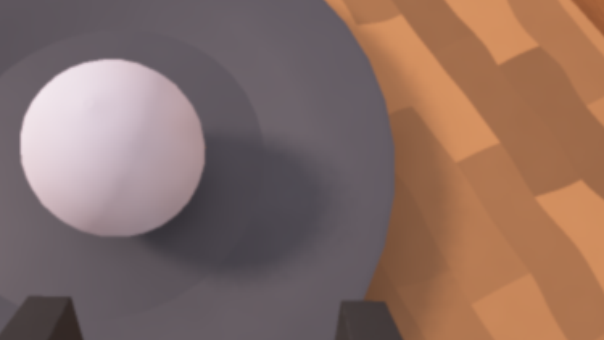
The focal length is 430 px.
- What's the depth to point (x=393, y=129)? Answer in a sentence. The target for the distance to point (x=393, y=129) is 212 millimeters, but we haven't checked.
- Point (x=393, y=129) is at a depth of 221 millimeters.
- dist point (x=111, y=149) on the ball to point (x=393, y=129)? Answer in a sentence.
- Point (x=111, y=149) on the ball and point (x=393, y=129) are 140 millimeters apart.
